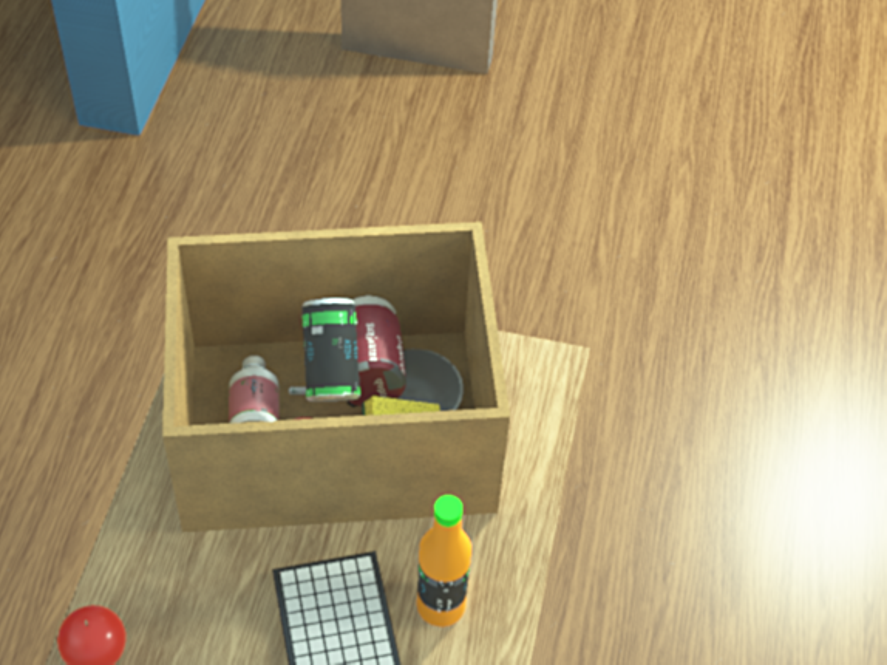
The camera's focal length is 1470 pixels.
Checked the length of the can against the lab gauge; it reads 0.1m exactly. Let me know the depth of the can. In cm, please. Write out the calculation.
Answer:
Actual size = 10.0 cm (as stated)
Opposite edges: (328, 299), (333, 399)
Apparent size = sqrt((333 - 328)^2 + (399 - 299)^2) = 100 px
Distance from the camera = focal length * actual size / apparent size = 1470 * 10.0 / 100 = 147.0 cm
